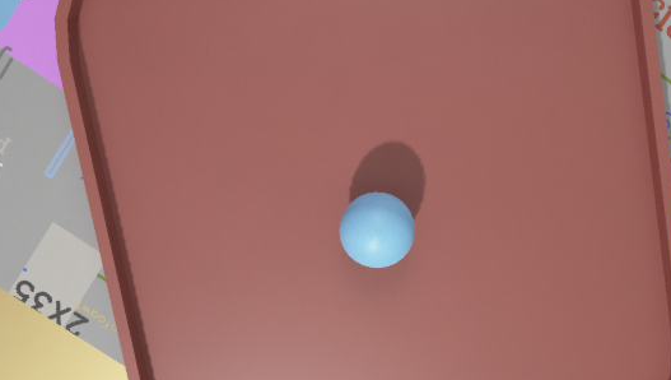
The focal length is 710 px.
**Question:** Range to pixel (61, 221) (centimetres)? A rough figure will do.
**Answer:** 36

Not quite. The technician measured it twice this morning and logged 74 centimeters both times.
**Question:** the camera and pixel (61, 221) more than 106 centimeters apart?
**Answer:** No.

